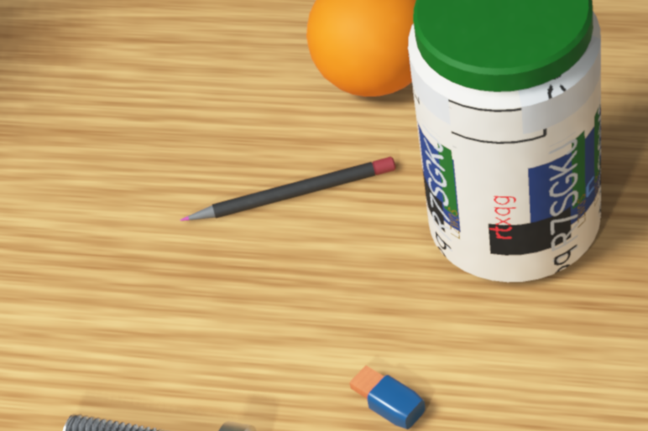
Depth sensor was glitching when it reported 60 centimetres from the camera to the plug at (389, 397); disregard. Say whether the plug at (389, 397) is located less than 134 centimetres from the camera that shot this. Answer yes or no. yes
